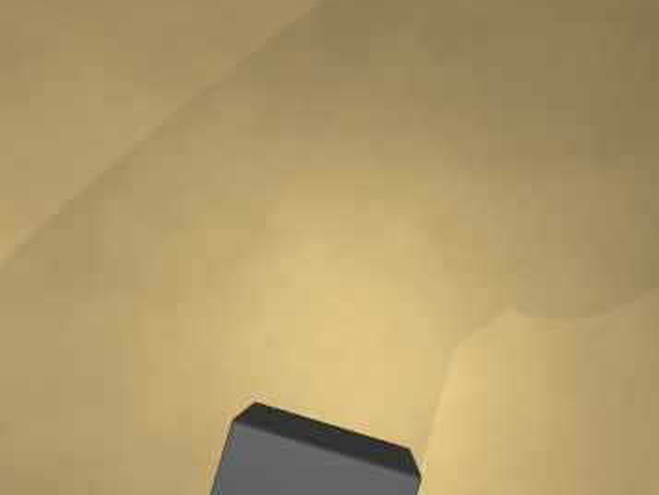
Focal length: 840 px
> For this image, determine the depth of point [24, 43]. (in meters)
Roughly 0.28 meters
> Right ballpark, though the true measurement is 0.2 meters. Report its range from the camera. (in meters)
0.2 meters
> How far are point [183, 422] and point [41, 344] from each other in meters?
Roughly 0.037 meters
